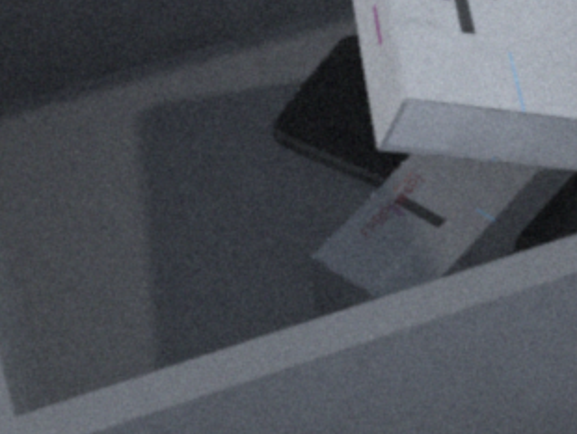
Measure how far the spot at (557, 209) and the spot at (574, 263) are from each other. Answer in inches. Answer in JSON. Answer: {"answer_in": 8.5}
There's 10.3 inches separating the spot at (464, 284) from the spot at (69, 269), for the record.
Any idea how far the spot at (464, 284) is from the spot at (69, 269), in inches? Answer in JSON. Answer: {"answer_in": 10.3}
